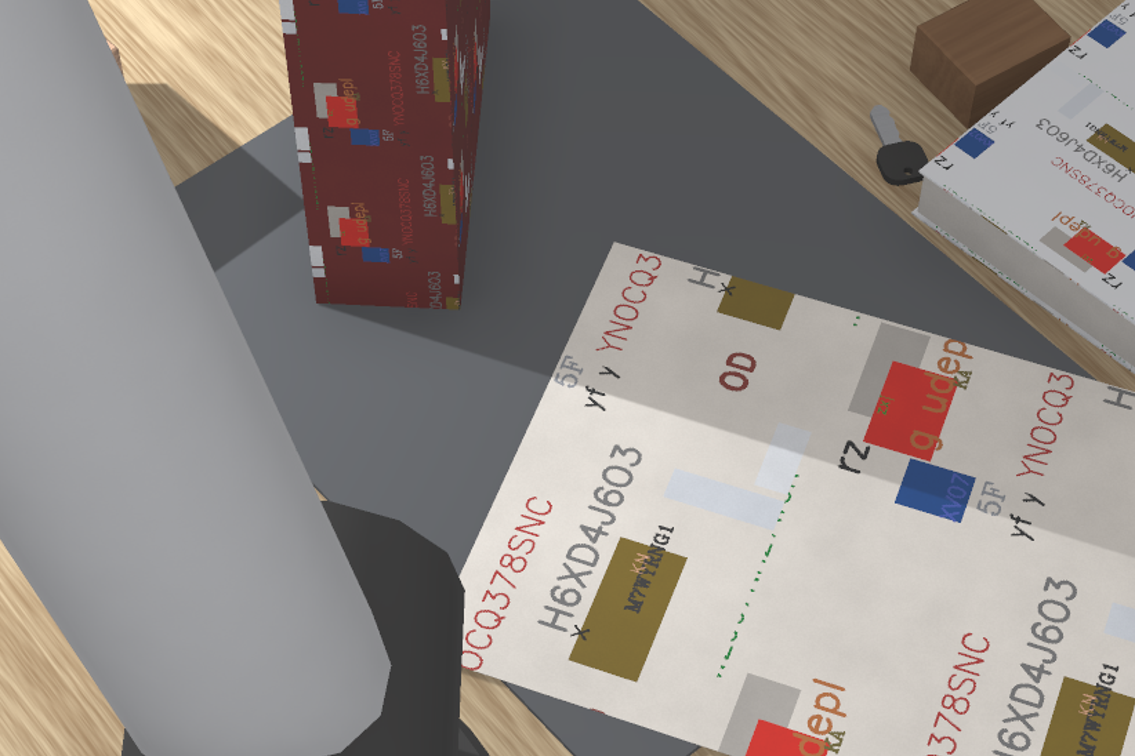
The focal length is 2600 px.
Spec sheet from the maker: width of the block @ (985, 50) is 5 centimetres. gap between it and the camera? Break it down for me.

True span ≈ 5.0 cm (as stated)
Edges: (929, 89), (1034, 2)
Apparent span = √((1034 − 929)² + (89 − 2)²) = 136 px
Depth = focal length × true span ÷ apparent span = 2600 × 5.0 ÷ 136 = 95.6 cm
